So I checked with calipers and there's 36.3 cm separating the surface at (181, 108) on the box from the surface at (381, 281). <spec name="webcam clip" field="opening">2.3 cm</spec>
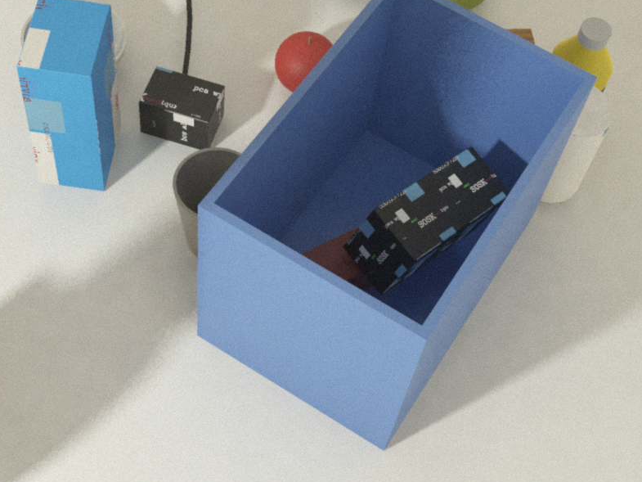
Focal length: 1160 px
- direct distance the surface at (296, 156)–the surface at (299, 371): 25.1 cm
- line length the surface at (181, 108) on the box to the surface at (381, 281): 36.3 cm
